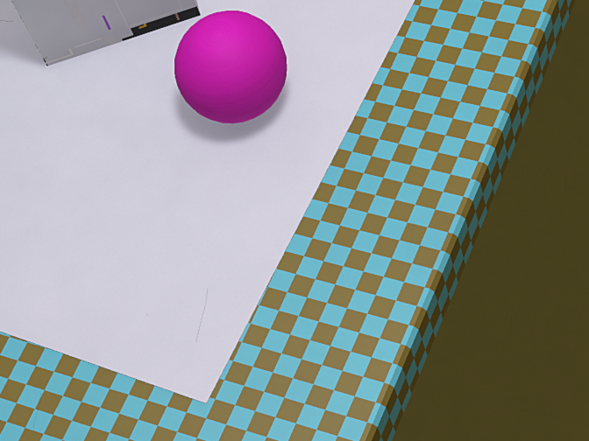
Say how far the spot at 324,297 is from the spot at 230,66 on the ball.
approx. 11.8 cm
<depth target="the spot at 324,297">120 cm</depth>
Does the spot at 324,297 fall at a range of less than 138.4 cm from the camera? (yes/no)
yes
